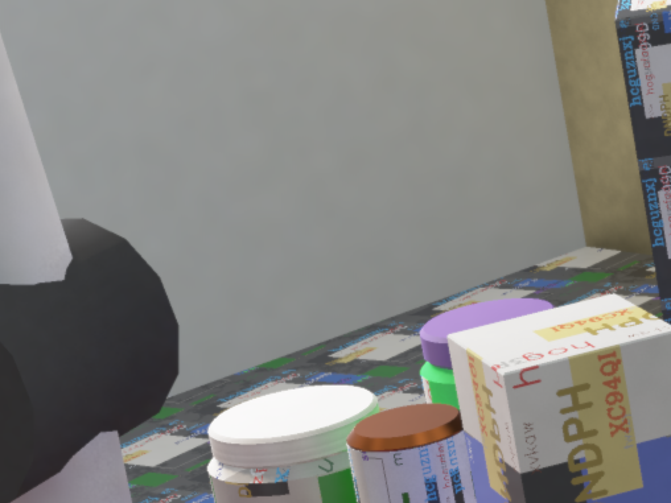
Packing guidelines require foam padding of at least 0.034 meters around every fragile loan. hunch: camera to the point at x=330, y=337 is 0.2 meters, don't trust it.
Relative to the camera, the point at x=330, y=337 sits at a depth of 5.5 meters.
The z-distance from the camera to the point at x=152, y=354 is 1.4 meters.
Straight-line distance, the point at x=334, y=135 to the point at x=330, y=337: 0.3 meters.
